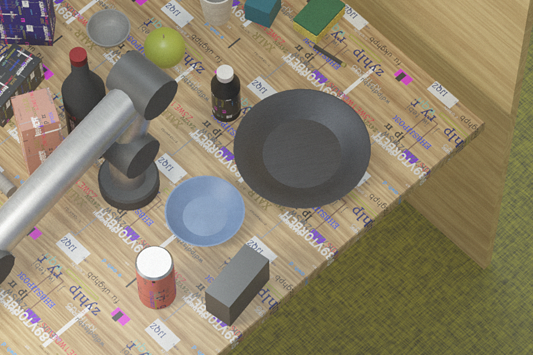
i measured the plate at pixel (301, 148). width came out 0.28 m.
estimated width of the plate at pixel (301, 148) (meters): 0.28
